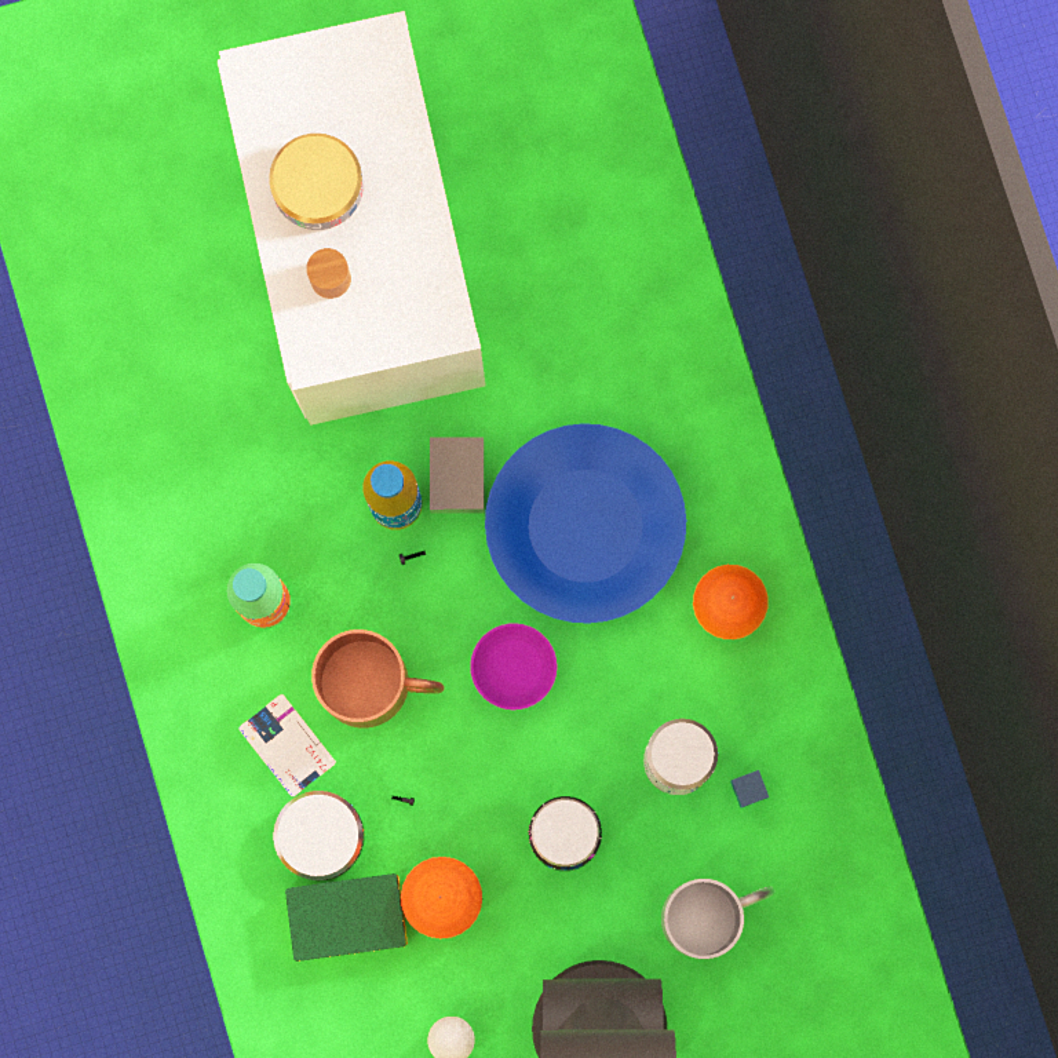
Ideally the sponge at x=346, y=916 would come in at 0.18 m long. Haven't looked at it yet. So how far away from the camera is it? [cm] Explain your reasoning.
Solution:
True size ~ 10.7 cm
Edge pixels: (290, 925), (402, 909)
Size in the image = sqrt((402 - 290)**2 + (925 - 909)**2) = 113 px
Focal length ~ 3080 px
Depth = focal length * true size / size in the image = 3080 * 10.7 / 113 = 291.6 cm
